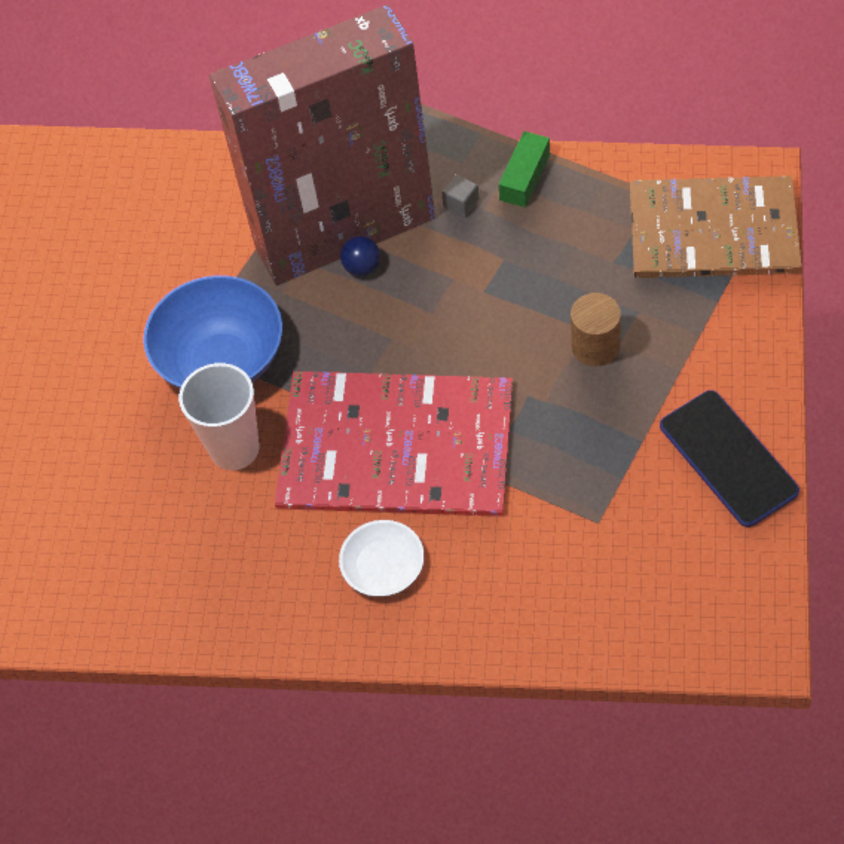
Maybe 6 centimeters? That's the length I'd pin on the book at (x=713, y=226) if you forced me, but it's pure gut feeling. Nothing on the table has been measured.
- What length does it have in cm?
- 18 centimeters
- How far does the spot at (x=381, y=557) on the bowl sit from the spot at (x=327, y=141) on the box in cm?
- 41 centimeters
